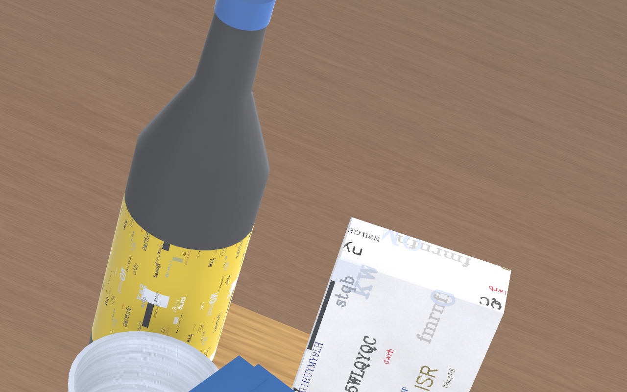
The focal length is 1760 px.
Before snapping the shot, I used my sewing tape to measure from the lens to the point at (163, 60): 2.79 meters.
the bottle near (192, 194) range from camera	0.953 meters
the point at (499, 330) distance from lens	2.494 meters
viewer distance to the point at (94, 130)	2.612 meters
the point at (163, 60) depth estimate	2.79 meters
